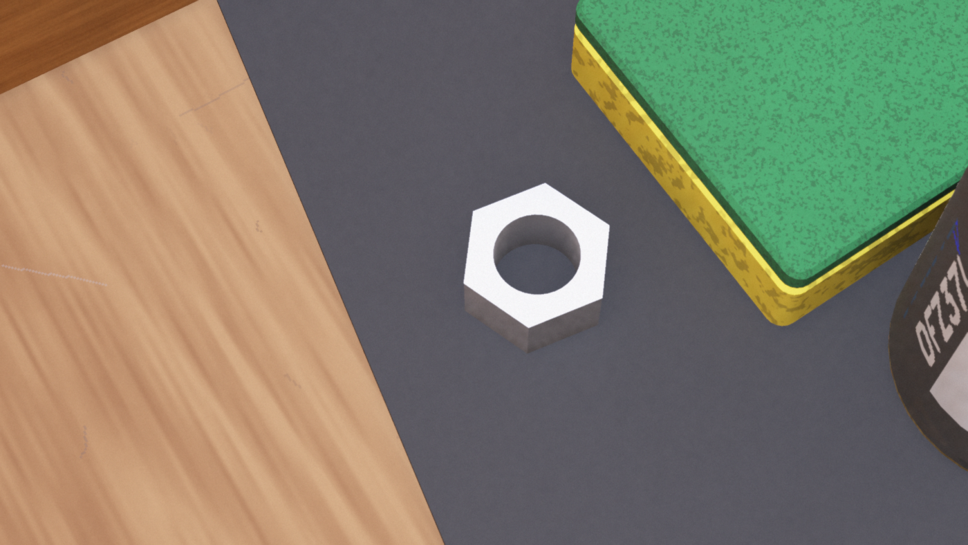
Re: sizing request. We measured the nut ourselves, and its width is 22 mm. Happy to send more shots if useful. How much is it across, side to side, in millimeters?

22 mm

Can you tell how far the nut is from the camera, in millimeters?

about 301 mm

